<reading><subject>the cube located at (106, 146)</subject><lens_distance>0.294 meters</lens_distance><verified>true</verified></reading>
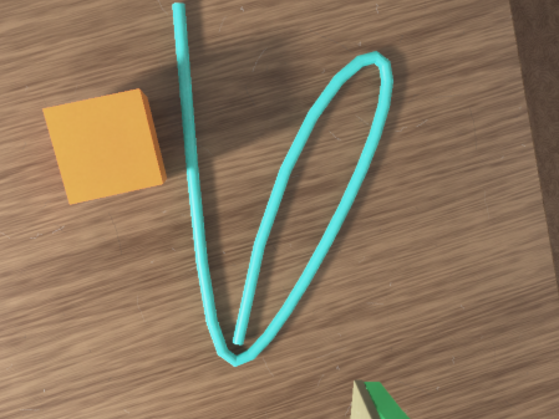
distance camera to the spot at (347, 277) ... 0.378 meters
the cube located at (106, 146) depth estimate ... 0.294 meters
